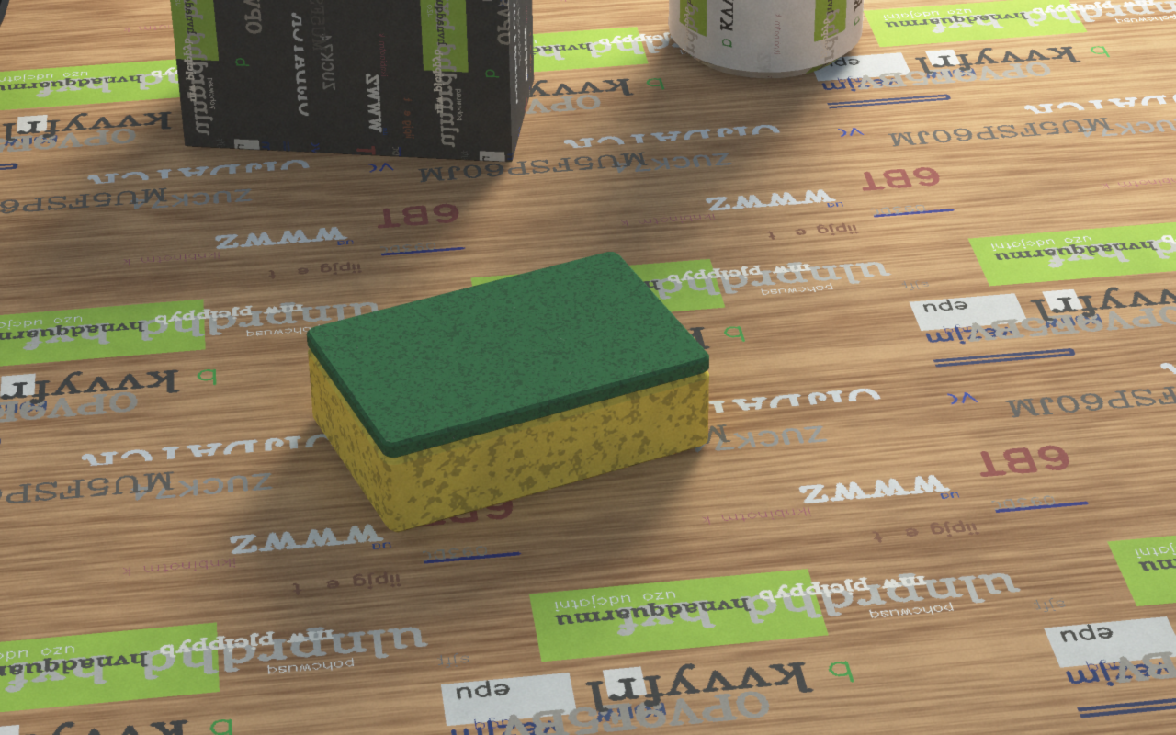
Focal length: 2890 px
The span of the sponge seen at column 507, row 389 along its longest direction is 0.123 m.
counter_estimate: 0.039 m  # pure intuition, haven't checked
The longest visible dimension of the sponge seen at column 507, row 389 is 0.123 m.
